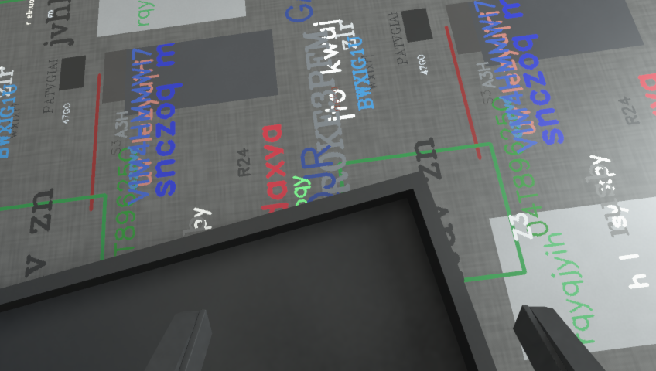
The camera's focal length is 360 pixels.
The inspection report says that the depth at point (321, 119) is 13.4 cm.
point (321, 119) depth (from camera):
13.4 cm.
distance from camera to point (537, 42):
13.8 cm.
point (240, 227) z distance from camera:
11 cm.
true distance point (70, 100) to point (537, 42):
18.1 cm.
